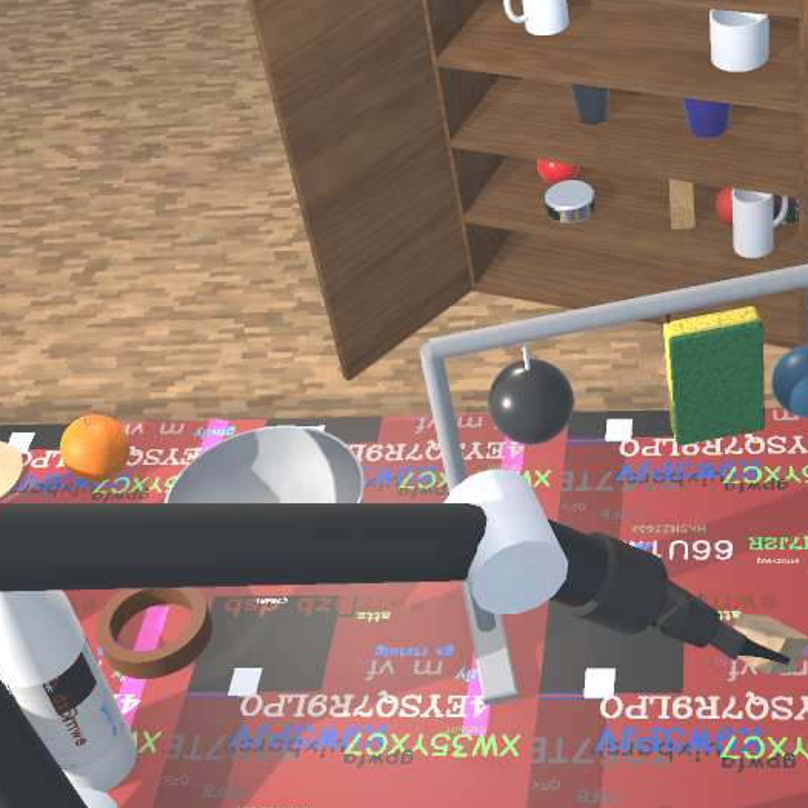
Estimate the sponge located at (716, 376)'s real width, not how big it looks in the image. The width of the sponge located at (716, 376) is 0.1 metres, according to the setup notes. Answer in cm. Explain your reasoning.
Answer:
Real span ~ 10.0 cm (your figure)
Answer: 10.0 cm
